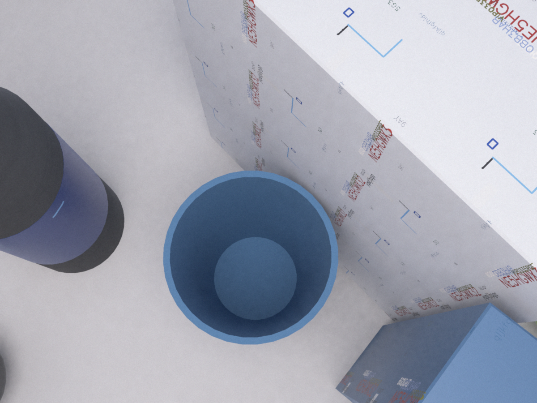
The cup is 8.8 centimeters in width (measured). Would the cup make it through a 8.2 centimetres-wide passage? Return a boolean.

False

